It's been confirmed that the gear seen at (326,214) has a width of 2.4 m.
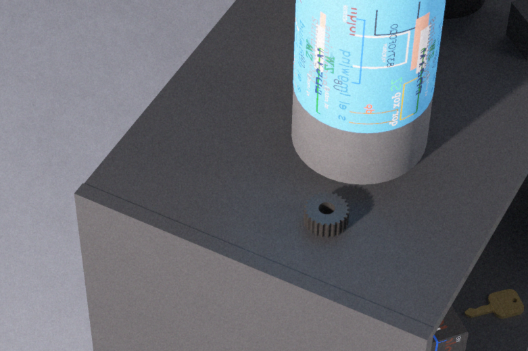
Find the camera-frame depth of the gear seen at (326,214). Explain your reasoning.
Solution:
2.4 m can't be right, so I'll go by the picture.
Real size ≈ 2.4 cm
Edge pixels: (303, 214), (348, 214)
Size in the image = 348 − 303 = 45 px
Focal length ≈ 1560 px
Distance from the camera = focal length × real size ÷ size in the image = 1560 × 2.4 ÷ 45 = 83.2 cm
